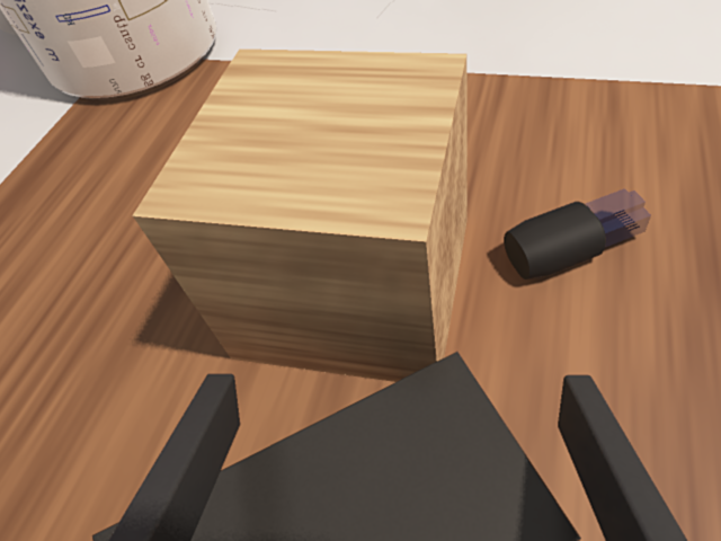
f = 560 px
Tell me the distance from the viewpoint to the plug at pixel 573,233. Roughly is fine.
About 0.14 meters

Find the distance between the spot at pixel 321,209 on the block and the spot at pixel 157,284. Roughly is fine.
About 0.09 meters

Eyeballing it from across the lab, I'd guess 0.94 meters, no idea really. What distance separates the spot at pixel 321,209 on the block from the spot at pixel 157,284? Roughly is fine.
About 0.09 meters

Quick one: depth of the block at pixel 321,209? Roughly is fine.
About 0.1 meters

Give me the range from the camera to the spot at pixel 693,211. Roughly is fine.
About 0.16 meters

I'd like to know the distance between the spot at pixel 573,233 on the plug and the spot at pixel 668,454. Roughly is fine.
About 0.06 meters

